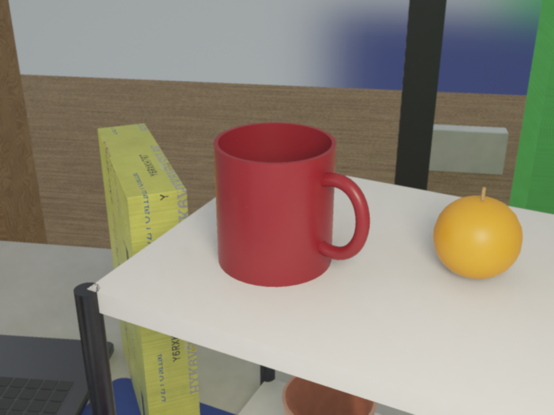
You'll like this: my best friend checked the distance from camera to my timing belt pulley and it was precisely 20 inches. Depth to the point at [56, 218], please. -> Around 120.2 inches.
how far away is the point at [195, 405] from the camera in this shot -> Around 28.6 inches.
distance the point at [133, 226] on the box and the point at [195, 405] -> Around 8.9 inches.
